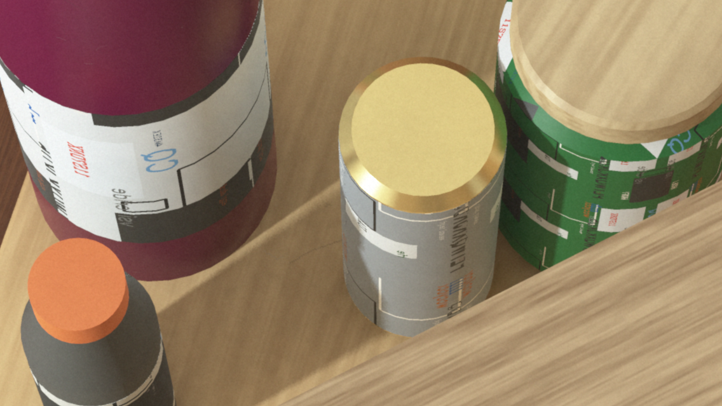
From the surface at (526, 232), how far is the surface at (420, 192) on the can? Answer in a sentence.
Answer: They're about 111 mm apart.
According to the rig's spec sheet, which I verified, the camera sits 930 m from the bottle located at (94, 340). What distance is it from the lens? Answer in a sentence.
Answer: I think there's been a mix-up: it looks like 929 mm, not 930 m.
